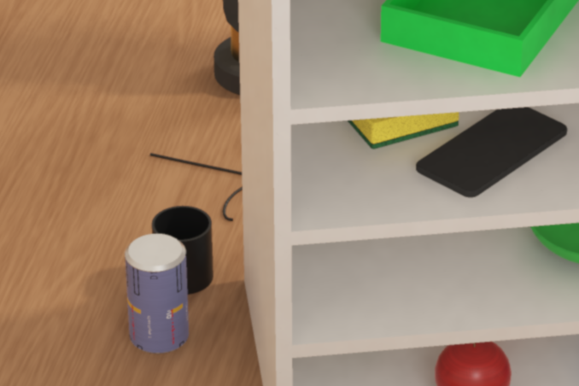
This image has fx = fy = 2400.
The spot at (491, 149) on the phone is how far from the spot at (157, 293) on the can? Roughly 0.41 meters.
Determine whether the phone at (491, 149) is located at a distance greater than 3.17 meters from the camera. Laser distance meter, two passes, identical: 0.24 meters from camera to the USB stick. No.
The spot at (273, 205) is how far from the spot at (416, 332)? Roughly 0.22 meters.
